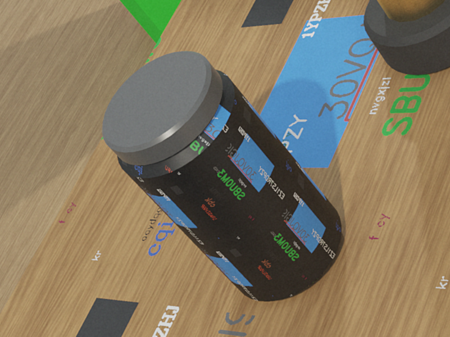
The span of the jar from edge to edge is 7.3 cm.
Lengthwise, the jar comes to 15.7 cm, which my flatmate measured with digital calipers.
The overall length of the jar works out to 15.7 cm.
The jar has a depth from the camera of 60 cm.
